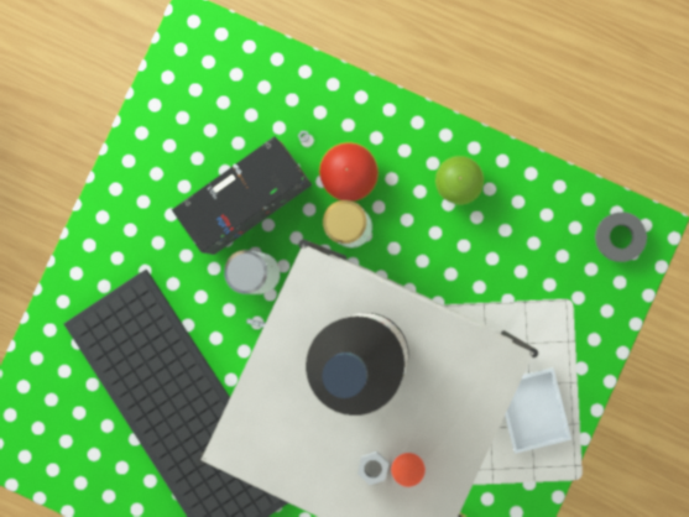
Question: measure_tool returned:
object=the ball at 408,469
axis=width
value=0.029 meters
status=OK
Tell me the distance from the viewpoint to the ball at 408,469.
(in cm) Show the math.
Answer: Actual size = 2.9 cm (your figure)
Edges: (392, 470), (424, 470)
Size in the image = 424 - 392 = 32 px
Focal length ≈ 1310 px
Depth = focal length × actual size / size in the image = 1310 × 2.9 / 32 = 118.7 cm
